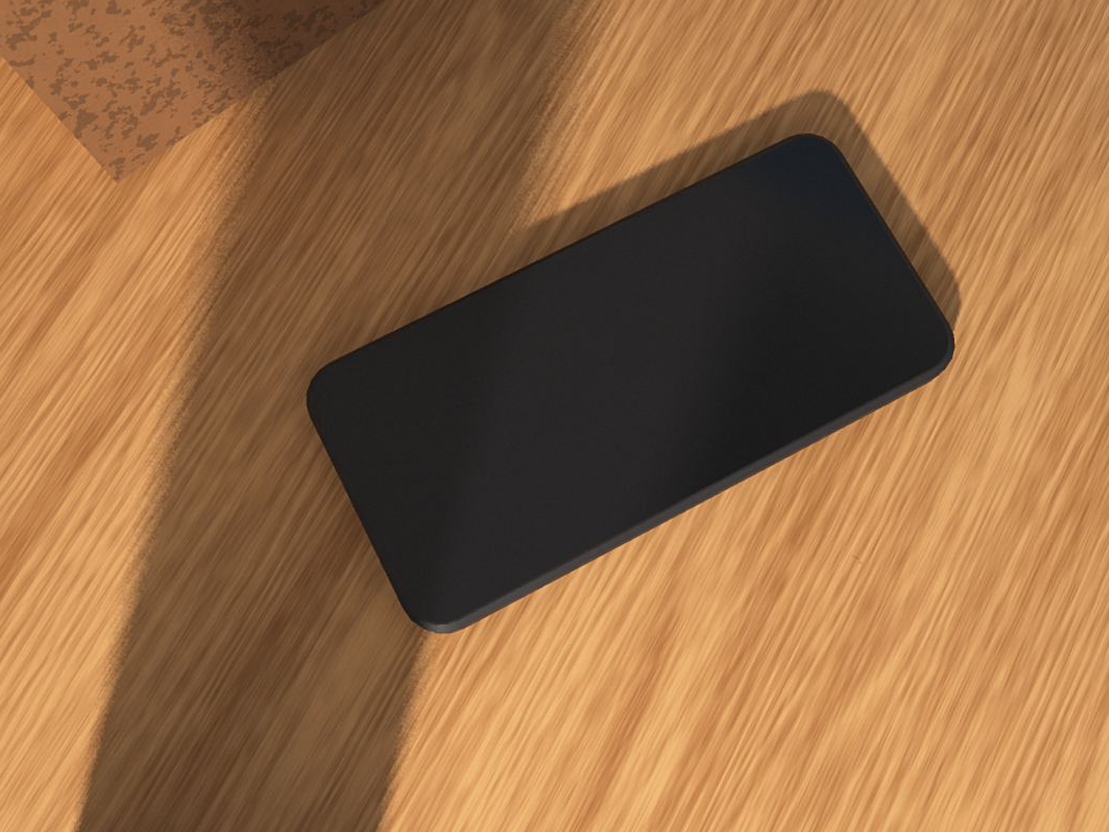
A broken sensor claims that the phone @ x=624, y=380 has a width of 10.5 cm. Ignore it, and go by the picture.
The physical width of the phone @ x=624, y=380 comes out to 6.8 cm.
